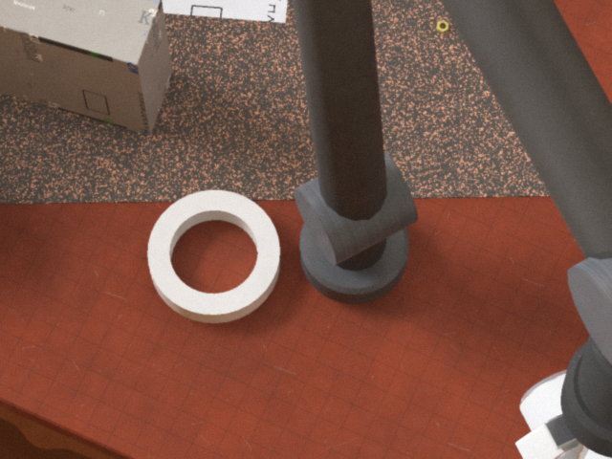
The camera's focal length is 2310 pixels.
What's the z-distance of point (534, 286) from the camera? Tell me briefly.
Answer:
In camera coordinates, point (534, 286) has a depth of 199 centimeters.
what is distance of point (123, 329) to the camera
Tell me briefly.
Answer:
Point (123, 329) has a depth from the camera of 198 centimeters.
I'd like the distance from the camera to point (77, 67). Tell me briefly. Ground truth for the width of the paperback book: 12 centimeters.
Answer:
Relative to the camera, point (77, 67) sits at a depth of 194 centimeters.
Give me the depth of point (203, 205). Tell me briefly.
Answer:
Measured from the camera, point (203, 205) is 199 centimeters away.
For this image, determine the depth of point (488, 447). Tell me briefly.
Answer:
The camera is separated from point (488, 447) by 194 centimeters.
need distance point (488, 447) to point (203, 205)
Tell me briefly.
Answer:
A string stretched from point (488, 447) to point (203, 205) would measure 32 centimeters.
